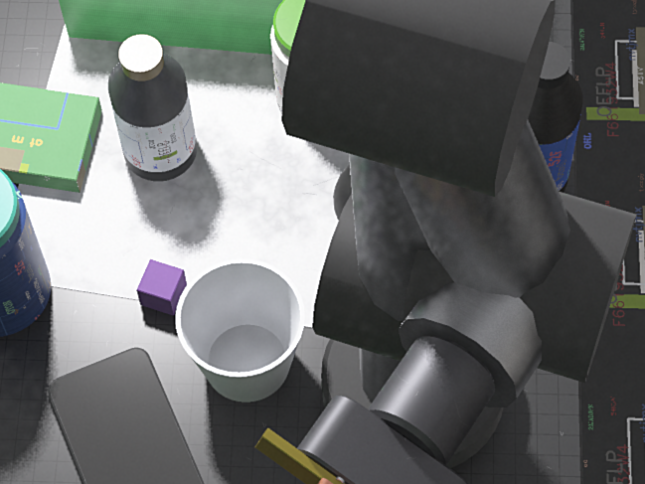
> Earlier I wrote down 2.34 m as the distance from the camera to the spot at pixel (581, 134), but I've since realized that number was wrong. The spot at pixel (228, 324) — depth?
1.37 m.
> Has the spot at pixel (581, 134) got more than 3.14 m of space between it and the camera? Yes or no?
No.
